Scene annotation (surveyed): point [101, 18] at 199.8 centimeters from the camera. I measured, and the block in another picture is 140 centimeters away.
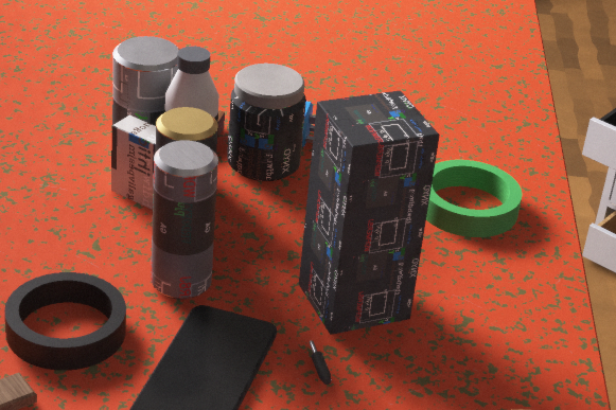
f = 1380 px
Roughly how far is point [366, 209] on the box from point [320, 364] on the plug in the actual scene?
16.5 centimeters

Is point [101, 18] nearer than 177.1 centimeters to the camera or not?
no

